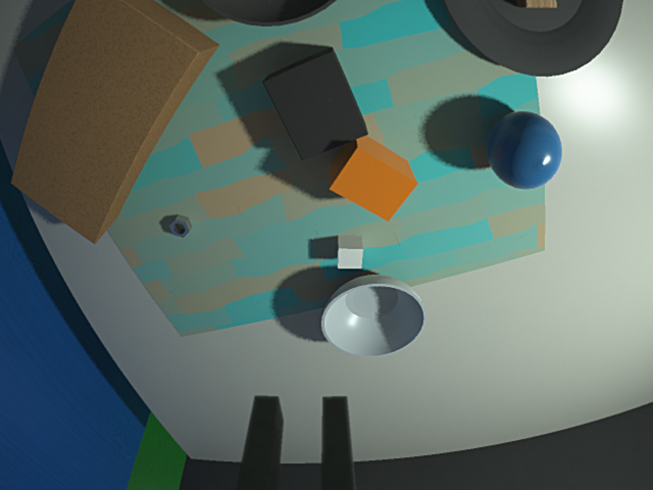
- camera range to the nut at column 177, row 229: 38 centimetres
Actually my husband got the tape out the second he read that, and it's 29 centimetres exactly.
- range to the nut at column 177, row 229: 29 centimetres
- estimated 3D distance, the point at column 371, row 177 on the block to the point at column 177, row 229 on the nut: 16 centimetres
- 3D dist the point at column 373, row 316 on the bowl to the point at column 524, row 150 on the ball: 20 centimetres
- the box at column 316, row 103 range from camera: 21 centimetres
